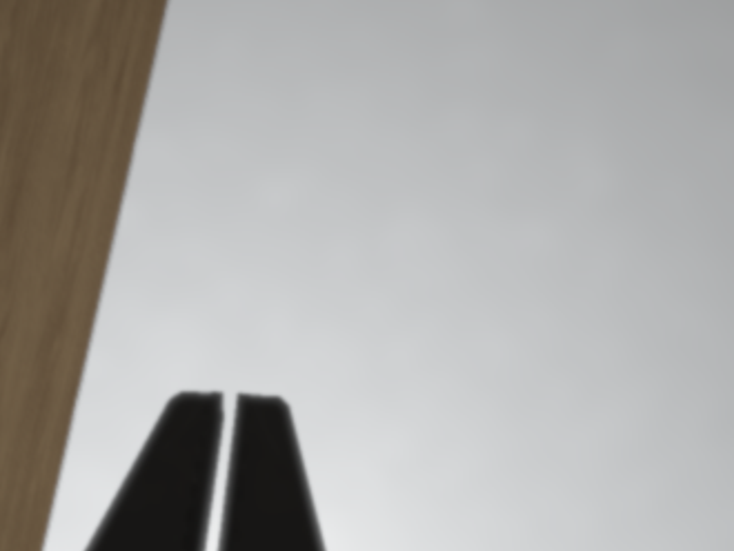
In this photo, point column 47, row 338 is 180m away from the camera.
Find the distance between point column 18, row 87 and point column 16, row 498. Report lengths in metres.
0.605m

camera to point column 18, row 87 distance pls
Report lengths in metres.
1.137m

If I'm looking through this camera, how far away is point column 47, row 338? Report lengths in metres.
It looks closer to 1.143m, so I'd double-check that 180m.

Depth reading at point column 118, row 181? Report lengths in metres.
1.136m

